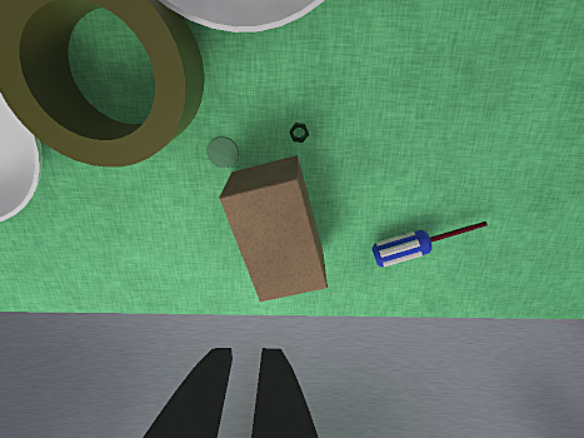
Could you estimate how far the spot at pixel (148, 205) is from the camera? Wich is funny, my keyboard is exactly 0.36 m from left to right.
Roughly 0.299 m.
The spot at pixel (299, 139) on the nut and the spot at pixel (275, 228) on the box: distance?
Roughly 0.071 m.
